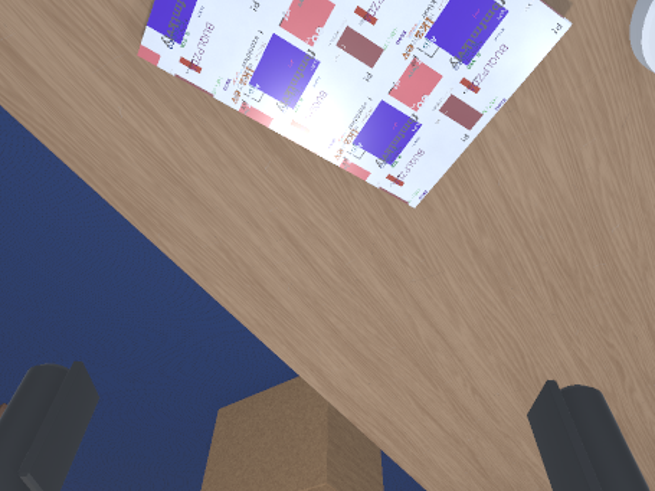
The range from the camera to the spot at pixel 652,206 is 434 millimetres.
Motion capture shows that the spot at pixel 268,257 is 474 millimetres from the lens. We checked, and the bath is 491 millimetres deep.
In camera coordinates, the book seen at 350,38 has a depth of 336 millimetres.
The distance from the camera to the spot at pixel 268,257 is 474 millimetres.
